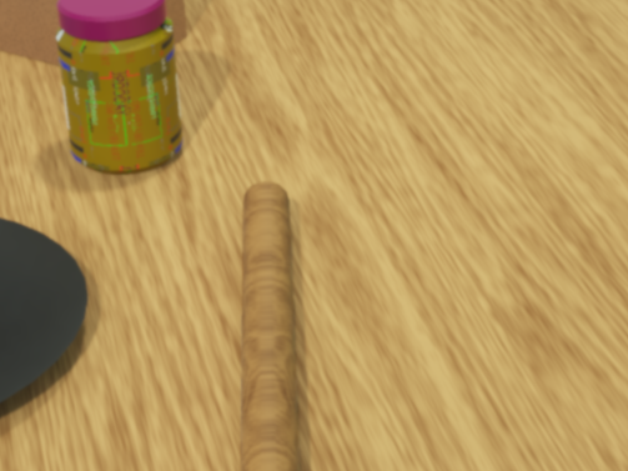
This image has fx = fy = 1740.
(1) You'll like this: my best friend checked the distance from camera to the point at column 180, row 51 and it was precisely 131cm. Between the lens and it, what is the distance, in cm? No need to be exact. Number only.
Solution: 131
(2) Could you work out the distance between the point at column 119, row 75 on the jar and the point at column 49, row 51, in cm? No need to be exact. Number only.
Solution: 21
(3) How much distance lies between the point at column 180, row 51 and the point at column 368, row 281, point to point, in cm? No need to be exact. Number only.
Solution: 36
